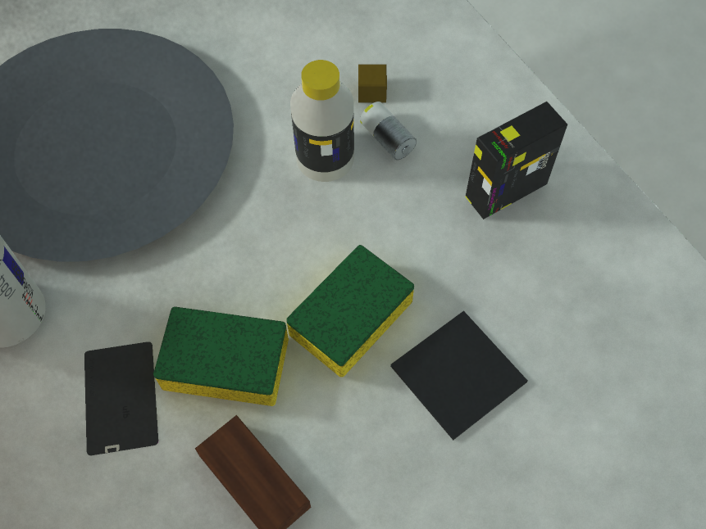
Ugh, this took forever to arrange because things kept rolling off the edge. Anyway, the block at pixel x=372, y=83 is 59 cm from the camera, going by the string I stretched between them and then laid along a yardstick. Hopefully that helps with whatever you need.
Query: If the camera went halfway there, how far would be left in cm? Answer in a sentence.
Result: That would be 29.5 cm.
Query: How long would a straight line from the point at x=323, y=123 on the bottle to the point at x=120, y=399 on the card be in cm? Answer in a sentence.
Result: The segment joining the point at x=323, y=123 on the bottle and the point at x=120, y=399 on the card has a length of 20.1 cm.
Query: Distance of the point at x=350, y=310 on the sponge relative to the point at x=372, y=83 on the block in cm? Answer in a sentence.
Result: Between the point at x=372, y=83 on the block and the point at x=350, y=310 on the sponge, the distance is 17.1 cm.
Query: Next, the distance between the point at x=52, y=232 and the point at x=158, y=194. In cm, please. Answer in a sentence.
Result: The point at x=52, y=232 and the point at x=158, y=194 are 6.9 cm apart.
